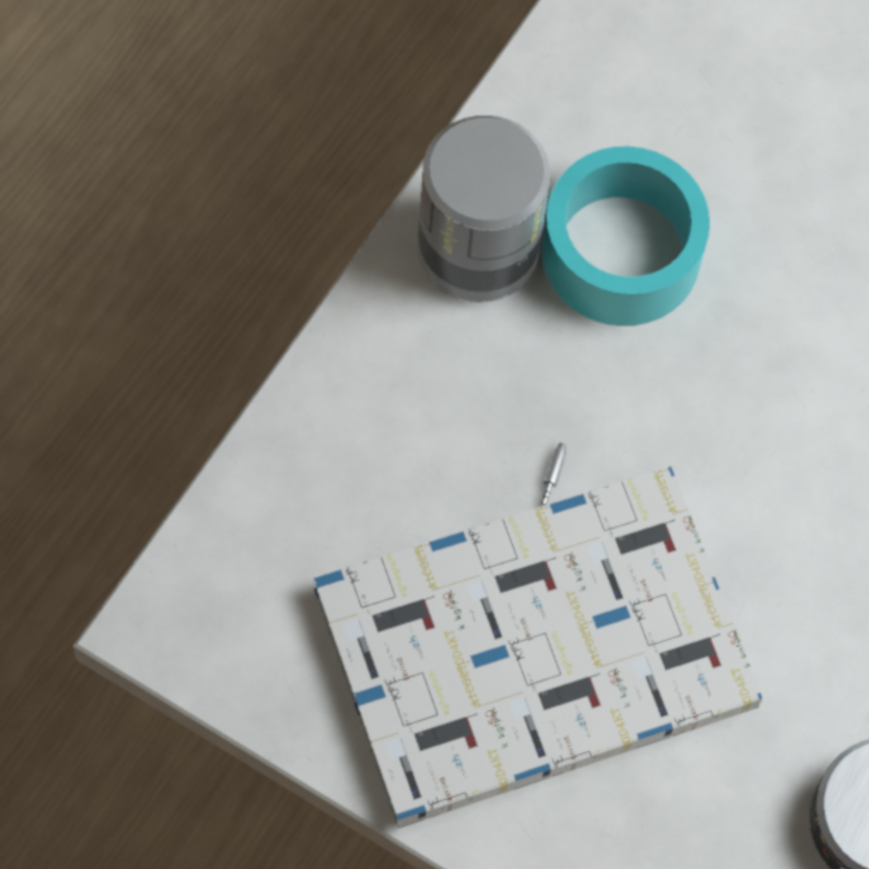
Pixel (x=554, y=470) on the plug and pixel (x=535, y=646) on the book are 11 cm apart.
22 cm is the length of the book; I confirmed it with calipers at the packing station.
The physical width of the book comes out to 15 cm.
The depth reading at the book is 176 cm.
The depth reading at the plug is 181 cm.
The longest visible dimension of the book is 22 cm.
